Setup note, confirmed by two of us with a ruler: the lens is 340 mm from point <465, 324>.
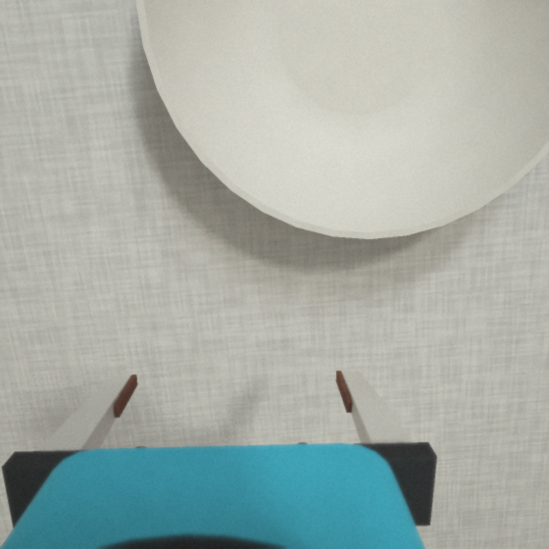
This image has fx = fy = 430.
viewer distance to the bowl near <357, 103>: 292 mm
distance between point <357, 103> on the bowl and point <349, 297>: 139 mm
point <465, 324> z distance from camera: 340 mm
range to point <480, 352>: 346 mm
